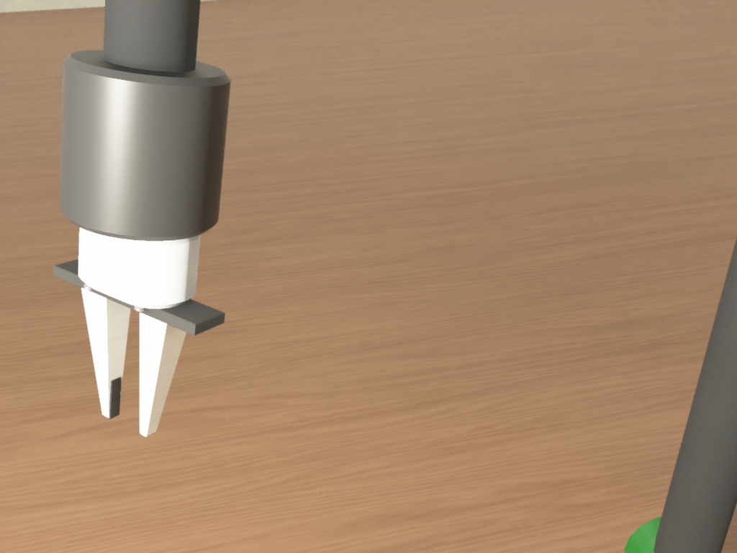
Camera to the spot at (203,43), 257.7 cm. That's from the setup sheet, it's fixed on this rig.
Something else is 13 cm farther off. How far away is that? 270.7 cm
